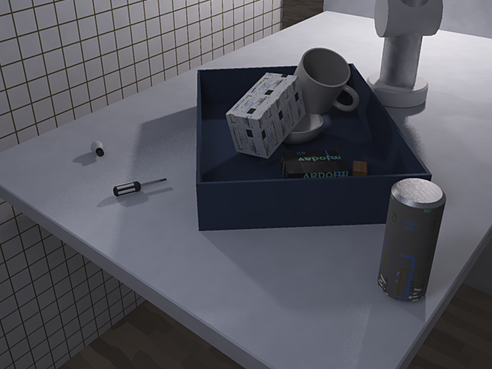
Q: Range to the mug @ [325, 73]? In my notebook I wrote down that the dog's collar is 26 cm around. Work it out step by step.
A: Actual size ≈ 8.8 cm
Edges: (301, 89), (349, 74)
Size in the image = √((349 − 301)² + (89 − 74)²) = 50 px
Focal length ≈ 530 px
Distance = focal length × actual size ÷ size in the image = 530 × 8.8 ÷ 50 = 93.3 cm
